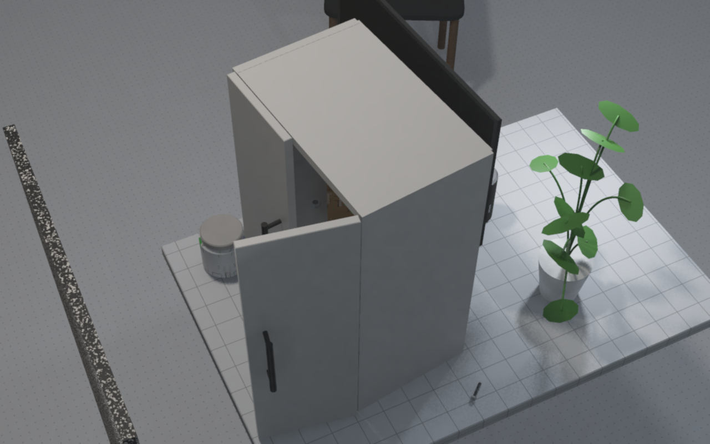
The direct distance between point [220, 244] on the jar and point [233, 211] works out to 1.36 m.
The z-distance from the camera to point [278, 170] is 1.62 m.
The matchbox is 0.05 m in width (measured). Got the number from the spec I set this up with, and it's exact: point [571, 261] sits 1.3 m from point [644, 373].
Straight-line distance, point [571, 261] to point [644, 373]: 1.3 m.
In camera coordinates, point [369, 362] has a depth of 1.78 m.
